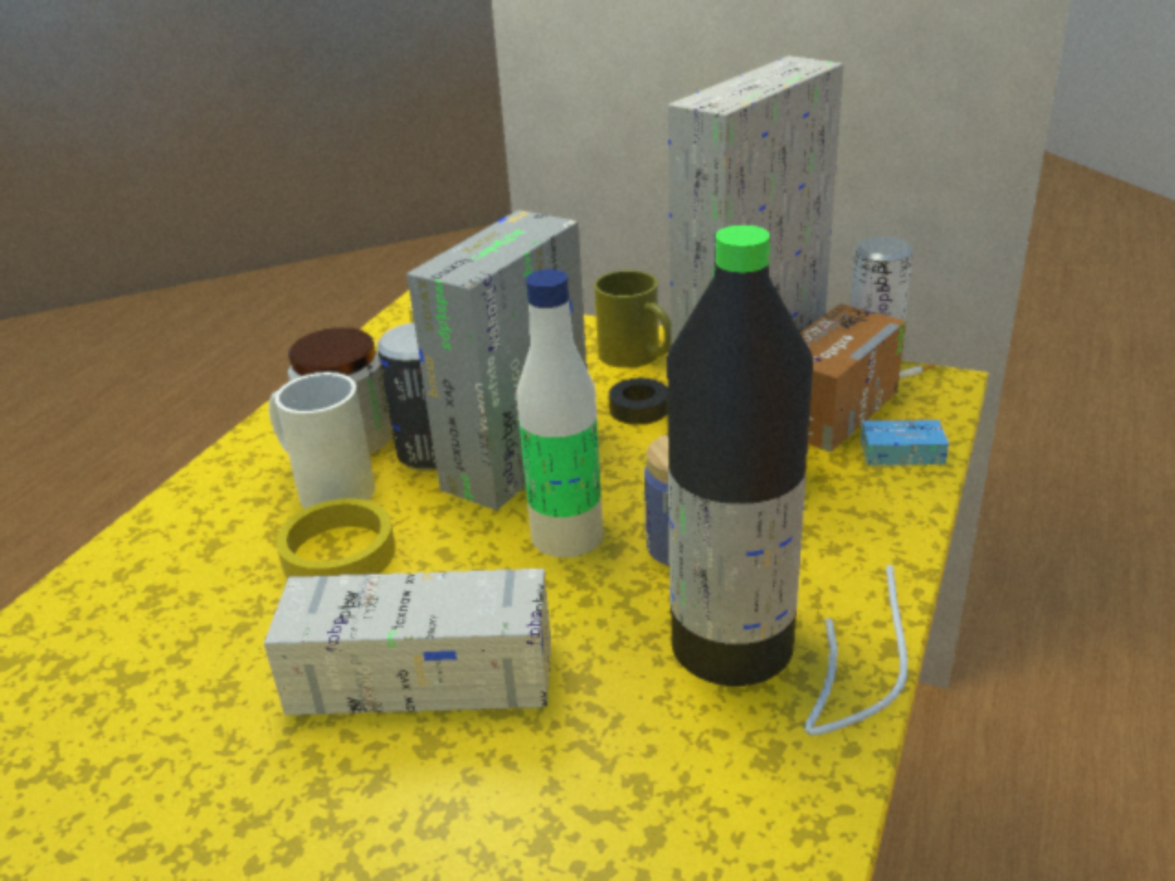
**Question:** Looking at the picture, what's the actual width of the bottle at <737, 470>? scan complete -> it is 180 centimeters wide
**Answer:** Roughly 8.4 centimeters. The 180 centimeters figure must have the wrong number or unit.

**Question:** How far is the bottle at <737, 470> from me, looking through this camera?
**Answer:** about 64.4 centimeters

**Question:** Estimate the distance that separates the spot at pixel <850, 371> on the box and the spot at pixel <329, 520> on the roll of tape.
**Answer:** about 47 centimeters

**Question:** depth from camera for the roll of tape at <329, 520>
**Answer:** about 91.3 centimeters

